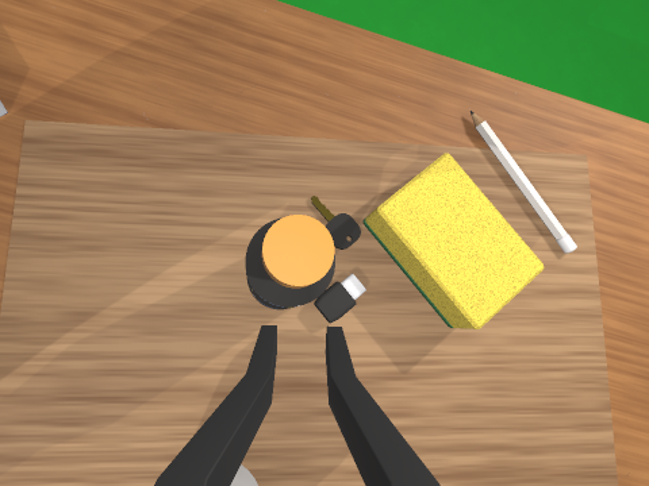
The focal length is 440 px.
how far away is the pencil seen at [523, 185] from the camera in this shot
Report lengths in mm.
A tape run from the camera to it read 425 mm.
425 mm.
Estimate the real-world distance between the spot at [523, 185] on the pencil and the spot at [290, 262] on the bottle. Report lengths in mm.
About 288 mm.
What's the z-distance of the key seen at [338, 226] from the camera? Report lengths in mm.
About 395 mm.
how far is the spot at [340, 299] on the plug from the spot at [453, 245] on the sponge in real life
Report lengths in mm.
About 101 mm.
